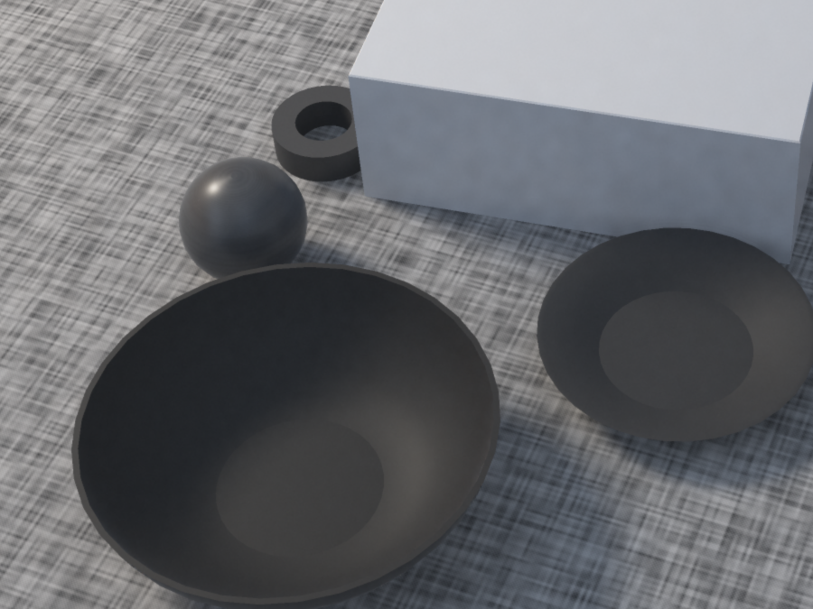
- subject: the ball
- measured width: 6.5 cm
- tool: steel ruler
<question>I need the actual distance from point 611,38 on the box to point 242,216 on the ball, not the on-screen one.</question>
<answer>21.2 cm</answer>
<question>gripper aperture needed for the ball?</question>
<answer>6.5 cm</answer>
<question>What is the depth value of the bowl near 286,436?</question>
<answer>96.1 cm</answer>
